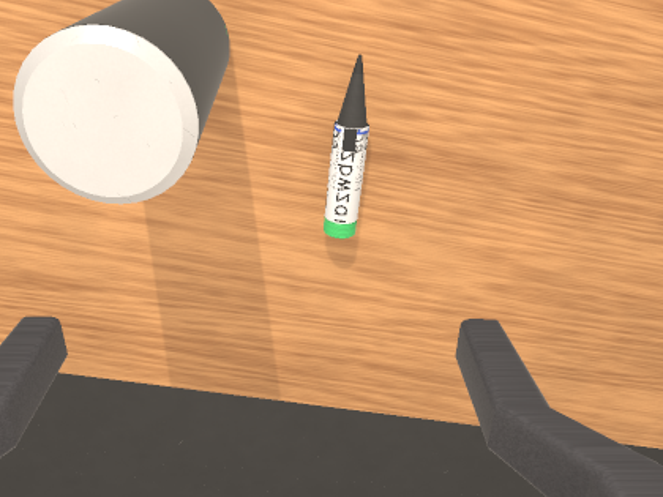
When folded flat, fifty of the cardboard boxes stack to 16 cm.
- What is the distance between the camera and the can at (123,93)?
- 16.5 cm
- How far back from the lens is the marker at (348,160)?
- 30.3 cm
